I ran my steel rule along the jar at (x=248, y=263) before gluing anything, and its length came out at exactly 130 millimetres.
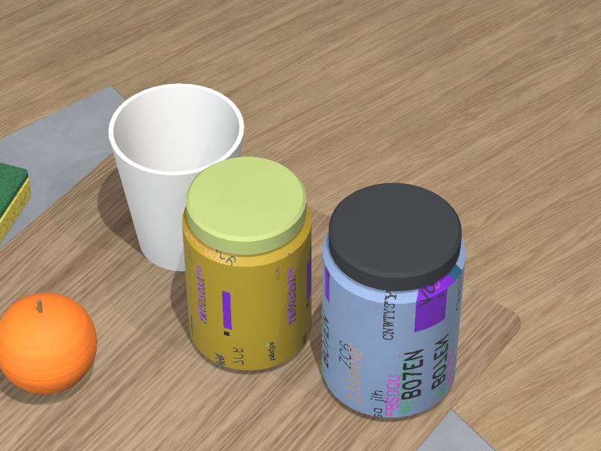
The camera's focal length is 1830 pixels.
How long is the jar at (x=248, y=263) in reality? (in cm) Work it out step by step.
True size ≈ 13.0 cm (as stated)
No estimate is needed, so the answer is 13.0 cm.
